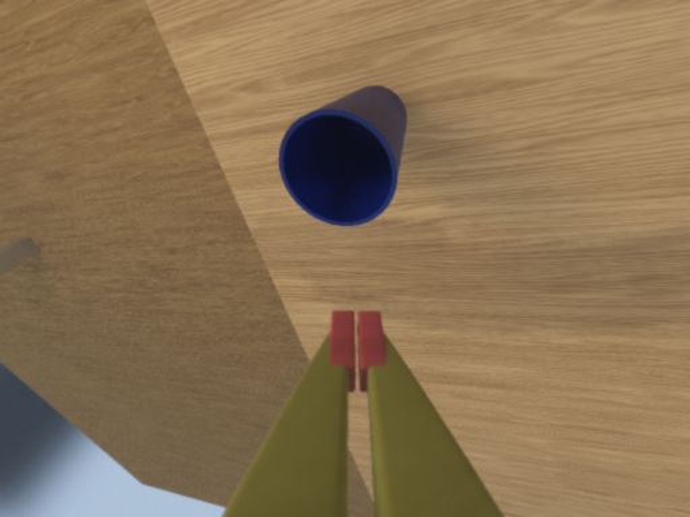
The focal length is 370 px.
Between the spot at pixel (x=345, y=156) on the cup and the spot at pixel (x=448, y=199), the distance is 96 millimetres.
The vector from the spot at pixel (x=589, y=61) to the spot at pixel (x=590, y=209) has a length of 107 millimetres.
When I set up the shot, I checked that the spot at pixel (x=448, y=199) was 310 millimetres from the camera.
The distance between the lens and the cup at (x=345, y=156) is 281 millimetres.
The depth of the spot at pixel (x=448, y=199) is 310 millimetres.
